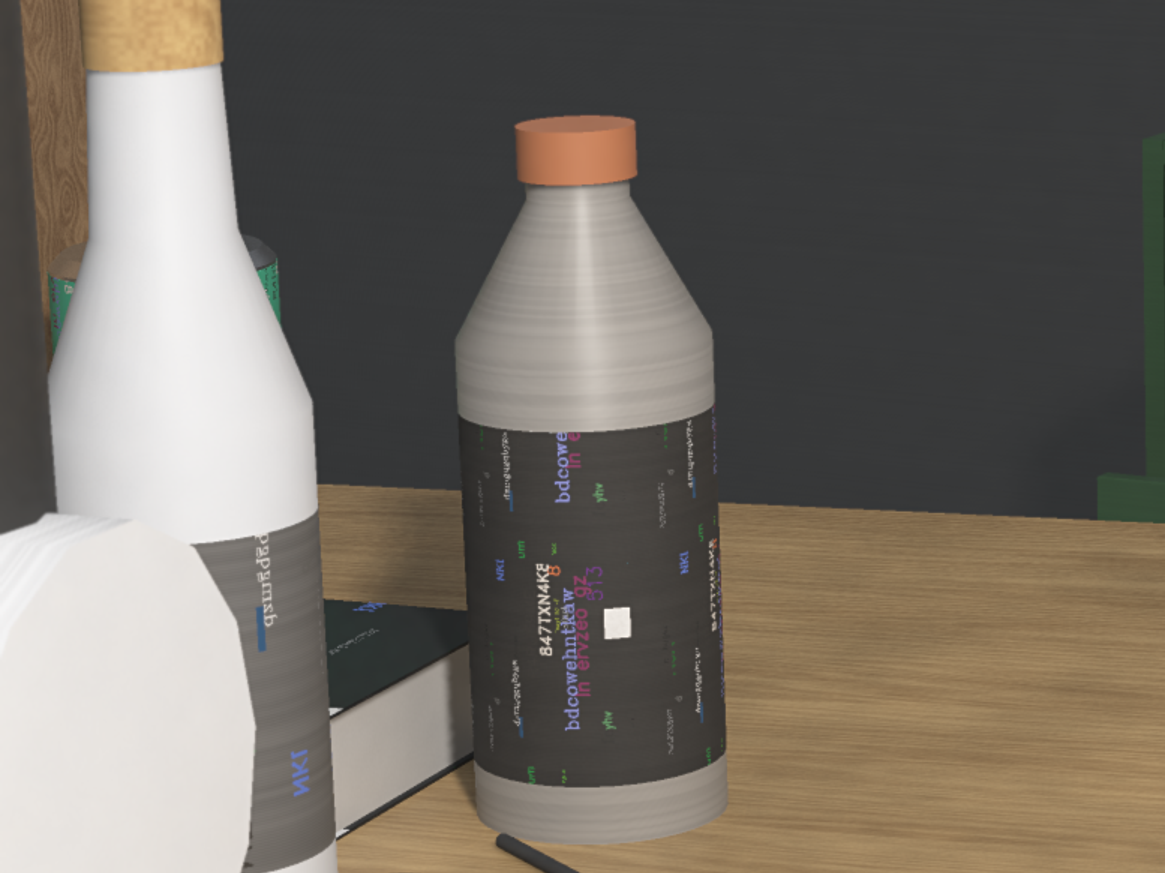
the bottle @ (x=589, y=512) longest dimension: 18.2cm.
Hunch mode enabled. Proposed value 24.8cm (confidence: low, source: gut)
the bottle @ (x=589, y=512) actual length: 18.2cm.
